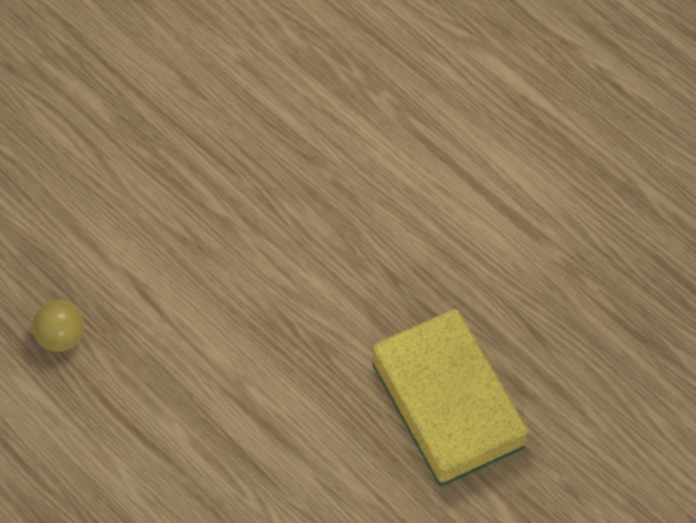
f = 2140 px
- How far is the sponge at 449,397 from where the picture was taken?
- approx. 159 centimetres
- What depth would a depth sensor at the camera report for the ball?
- approx. 163 centimetres
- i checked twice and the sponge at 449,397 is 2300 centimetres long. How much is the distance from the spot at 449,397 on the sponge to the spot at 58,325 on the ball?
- approx. 30 centimetres
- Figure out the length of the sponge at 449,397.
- About 12 centimetres, going by the photo. Is 2300 centimetres a typo?
